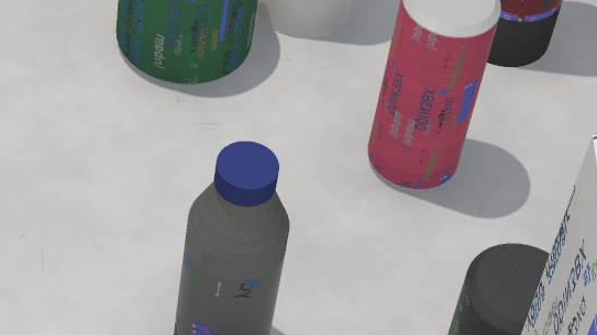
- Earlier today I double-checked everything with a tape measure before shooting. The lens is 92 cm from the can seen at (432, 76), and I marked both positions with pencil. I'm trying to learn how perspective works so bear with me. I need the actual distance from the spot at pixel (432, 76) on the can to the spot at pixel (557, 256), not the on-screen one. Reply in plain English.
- The distance from the spot at pixel (432, 76) on the can to the spot at pixel (557, 256) is 25 cm.
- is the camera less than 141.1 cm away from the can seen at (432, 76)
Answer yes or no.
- yes
